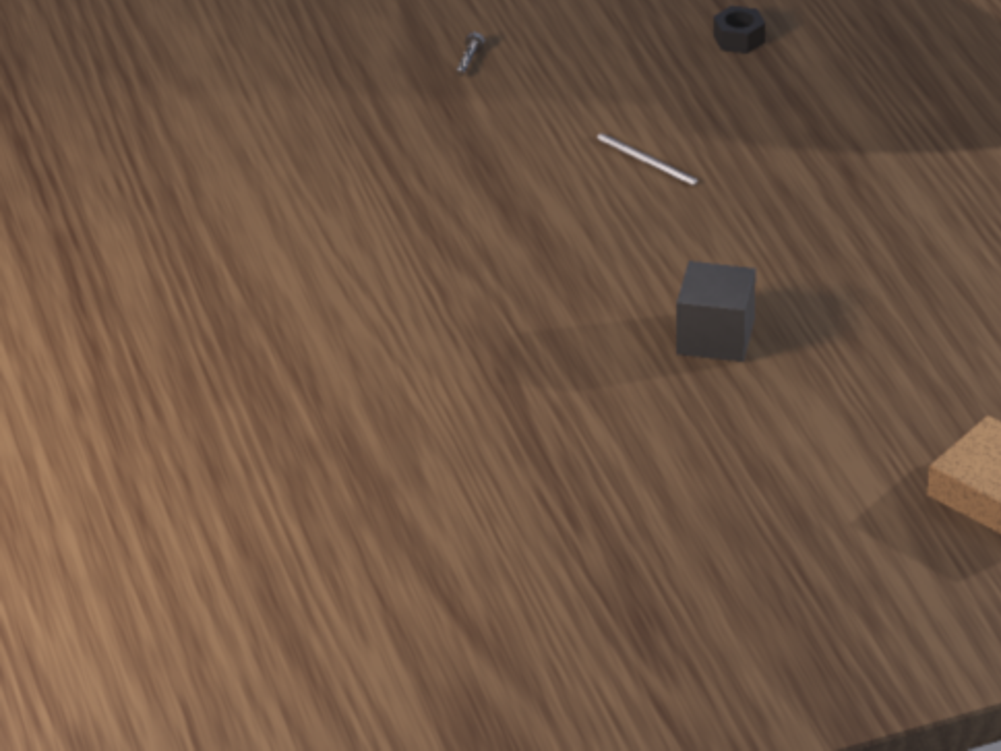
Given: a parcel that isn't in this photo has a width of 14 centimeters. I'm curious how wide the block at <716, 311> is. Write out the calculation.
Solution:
Distance from the camera ≈ 203.2 cm
Edges: (676, 307), (754, 315)
Apparent span = sqrt((754 - 676)^2 + (315 - 307)^2) = 78 px
Focal length ≈ 3340 px
Real span = distance from the camera * apparent span / focal length = 203.2 * 78 / 3340 = 4.7 cm
